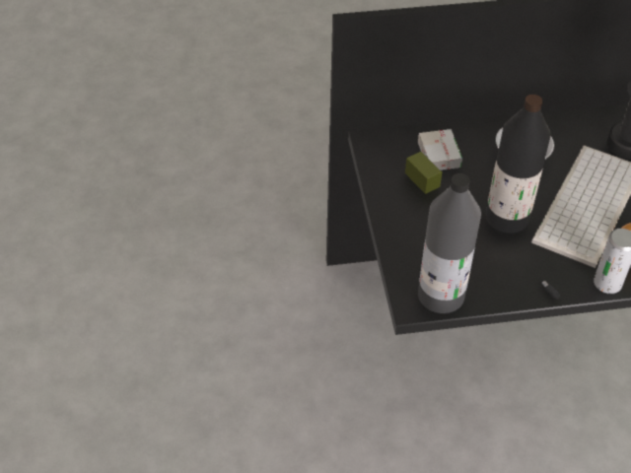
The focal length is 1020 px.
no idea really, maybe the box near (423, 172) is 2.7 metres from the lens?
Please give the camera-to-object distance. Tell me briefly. 2.06 metres or so.
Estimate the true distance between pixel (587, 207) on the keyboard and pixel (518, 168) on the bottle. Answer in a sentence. I'd say 0.25 metres.
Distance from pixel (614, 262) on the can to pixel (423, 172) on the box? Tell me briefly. Looks like 0.43 metres.
